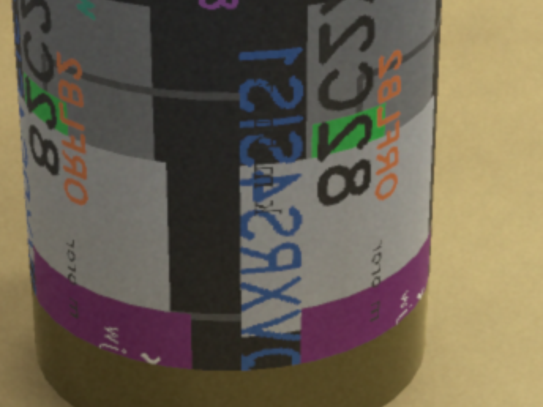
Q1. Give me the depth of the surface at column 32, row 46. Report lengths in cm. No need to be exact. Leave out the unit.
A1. 32

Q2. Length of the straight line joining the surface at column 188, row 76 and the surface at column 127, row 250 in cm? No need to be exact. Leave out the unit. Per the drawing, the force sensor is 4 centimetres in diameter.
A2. 3

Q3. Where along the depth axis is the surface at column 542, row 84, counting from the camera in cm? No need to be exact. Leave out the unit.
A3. 46

